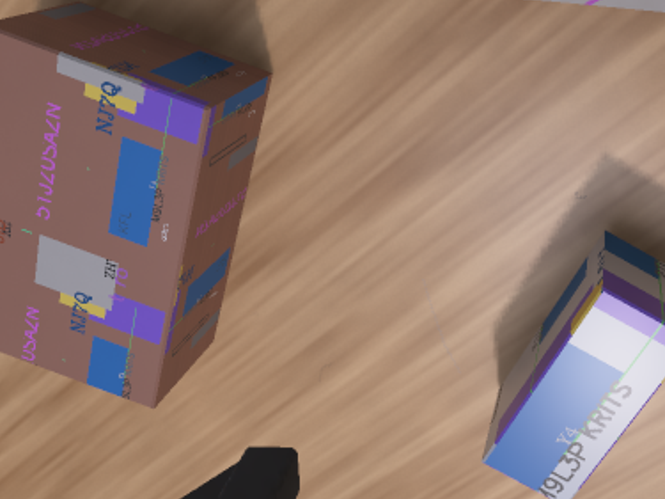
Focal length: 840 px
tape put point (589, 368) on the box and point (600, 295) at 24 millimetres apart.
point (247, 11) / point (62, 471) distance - 217 millimetres.
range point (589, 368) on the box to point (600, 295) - 24 millimetres.
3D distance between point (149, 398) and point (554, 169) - 149 millimetres.
